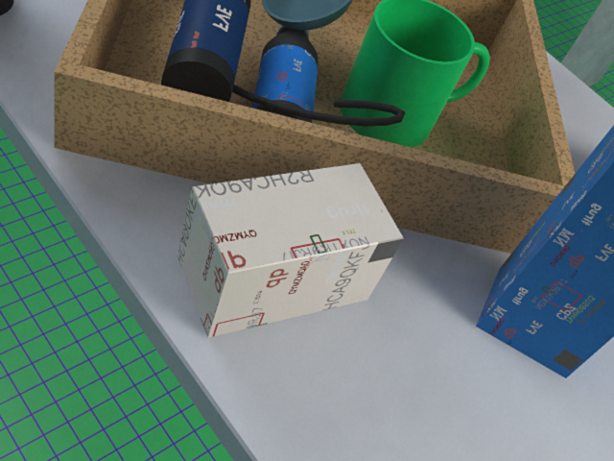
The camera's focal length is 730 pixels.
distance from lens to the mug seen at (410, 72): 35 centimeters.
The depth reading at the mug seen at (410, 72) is 35 centimeters.
